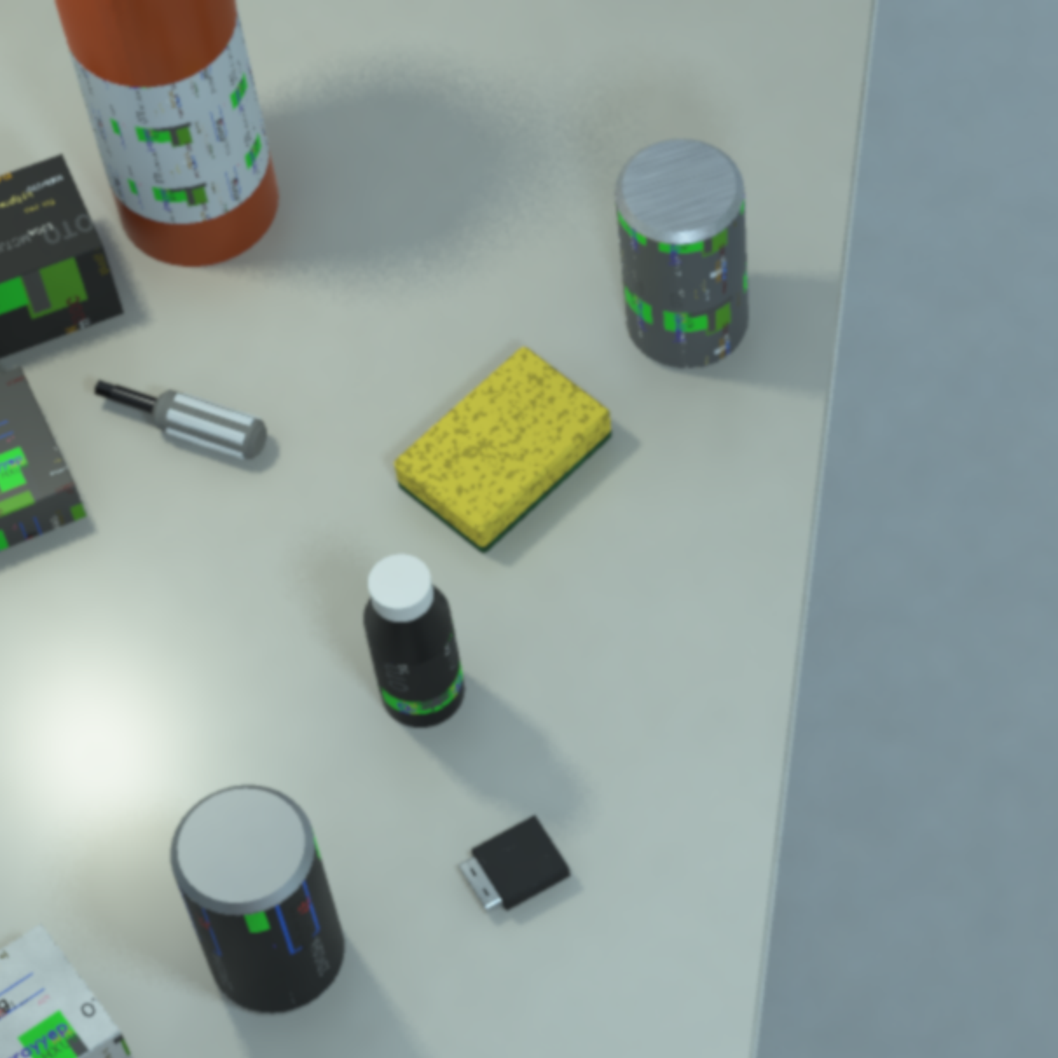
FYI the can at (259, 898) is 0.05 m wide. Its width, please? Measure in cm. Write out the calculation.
Real span ≈ 5.0 cm, as given
There's nothing to calculate: the width is 5.0 cm.
